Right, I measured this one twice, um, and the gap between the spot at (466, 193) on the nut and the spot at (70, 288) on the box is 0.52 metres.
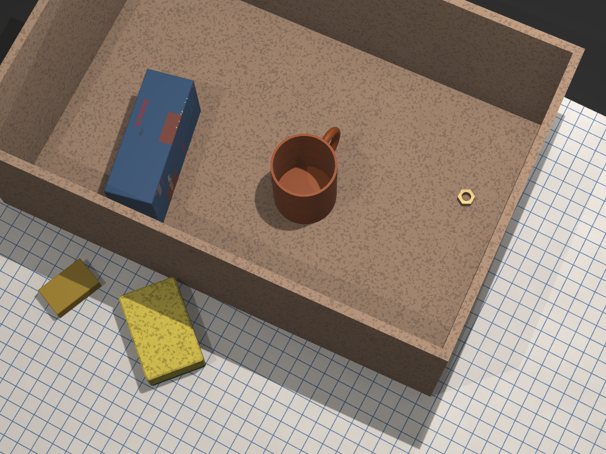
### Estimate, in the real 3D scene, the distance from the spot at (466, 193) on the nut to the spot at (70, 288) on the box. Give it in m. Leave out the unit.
0.52

